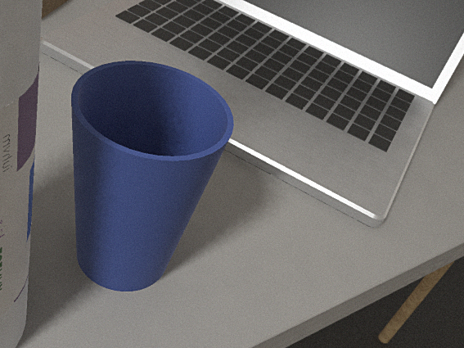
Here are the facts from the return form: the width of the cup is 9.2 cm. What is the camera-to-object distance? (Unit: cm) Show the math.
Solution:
Physical span = 9.2 cm (your figure)
Endpoints: (73, 177), (212, 173)
Span in pixels = √((212 - 73)² + (177 - 173)²) = 139 px
Focal length ≈ 580 px
Distance from the camera = focal length × physical span / span in pixels = 580 × 9.2 / 139 = 38.4 cm
